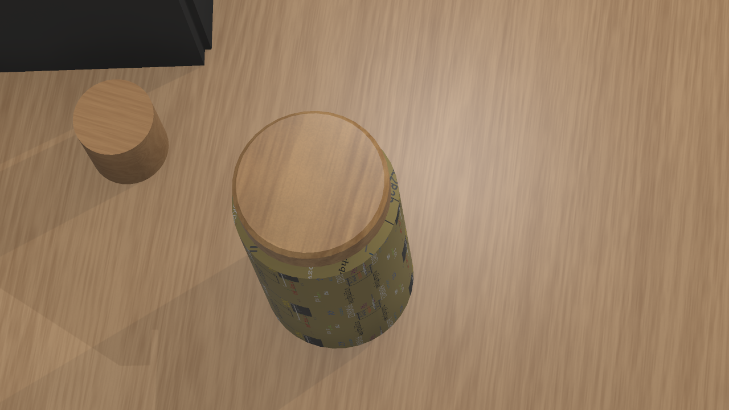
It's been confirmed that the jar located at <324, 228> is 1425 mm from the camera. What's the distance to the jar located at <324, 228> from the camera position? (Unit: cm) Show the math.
Distance from the camera: about 142.5 cm (as stated)
Answer: 142.5 cm
